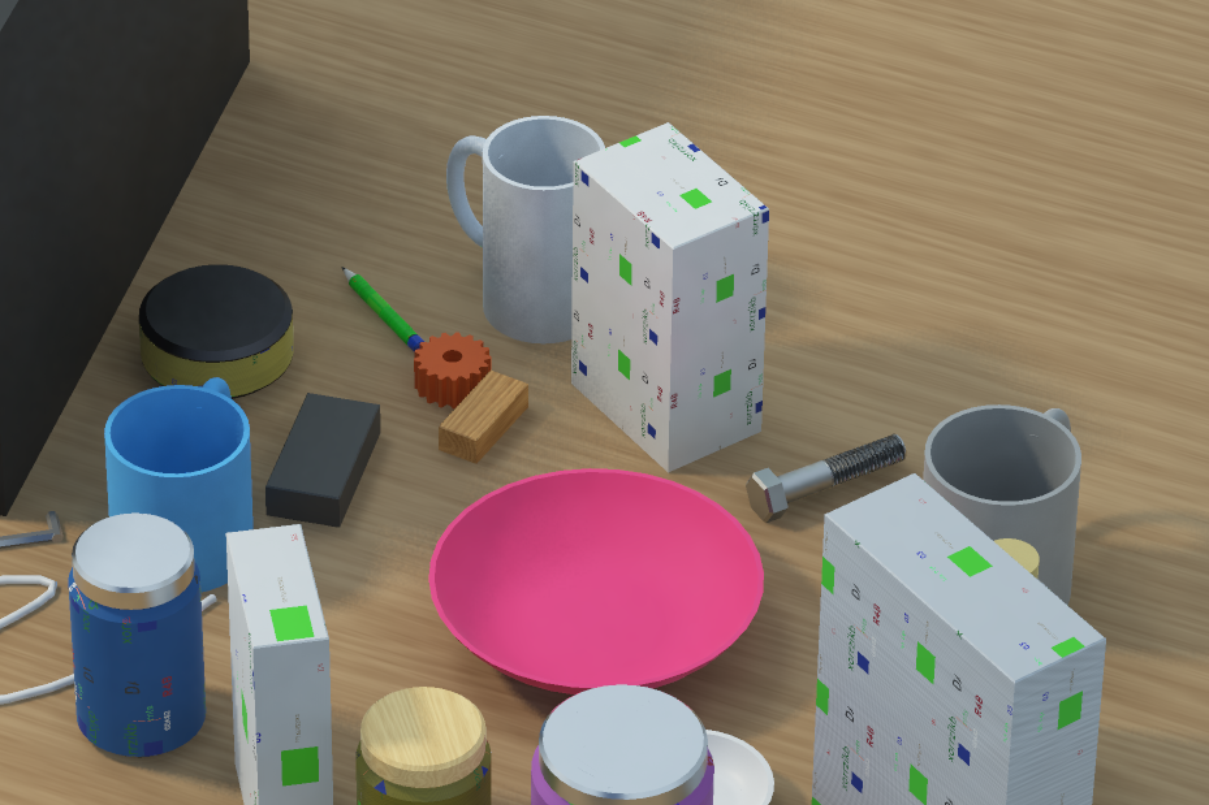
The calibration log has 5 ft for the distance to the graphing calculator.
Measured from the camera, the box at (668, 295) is 11 ft away.
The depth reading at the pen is 11 ft.
